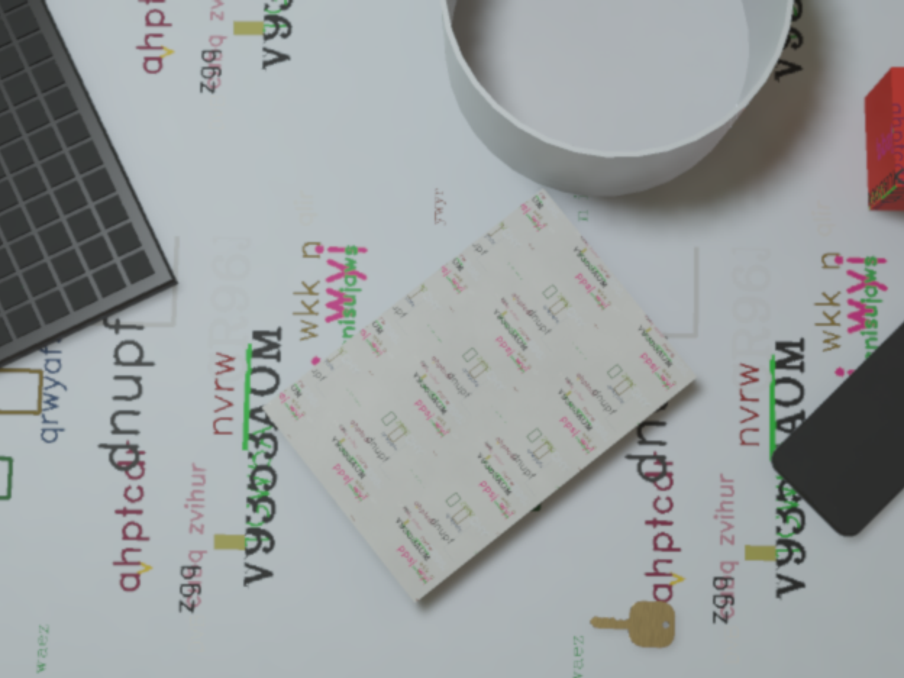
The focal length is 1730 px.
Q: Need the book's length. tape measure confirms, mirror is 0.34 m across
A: 0.215 m
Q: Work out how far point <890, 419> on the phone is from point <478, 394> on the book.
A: 0.251 m
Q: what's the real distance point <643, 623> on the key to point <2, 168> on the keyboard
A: 0.479 m
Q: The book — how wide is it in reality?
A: 0.146 m
